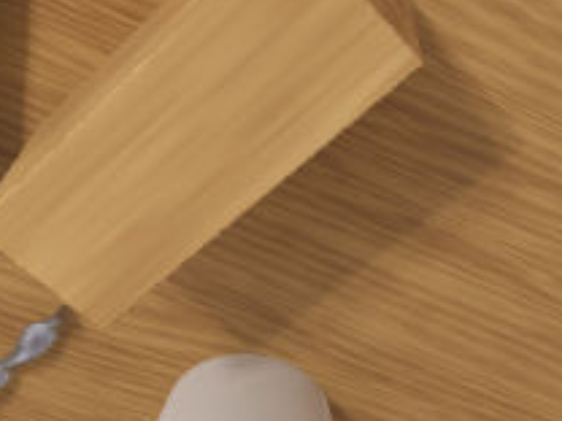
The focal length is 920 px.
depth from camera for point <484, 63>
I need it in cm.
approx. 27.5cm
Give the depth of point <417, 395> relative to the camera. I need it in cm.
approx. 33.7cm
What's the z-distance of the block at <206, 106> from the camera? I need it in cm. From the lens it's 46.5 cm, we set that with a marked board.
46.5cm
